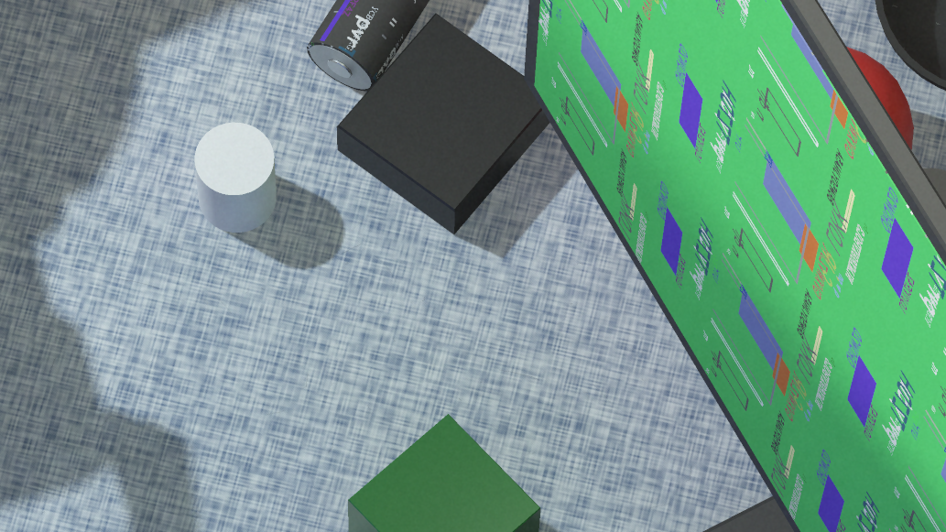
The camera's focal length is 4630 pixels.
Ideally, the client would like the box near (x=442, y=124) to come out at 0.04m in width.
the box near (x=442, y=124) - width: 0.07m.
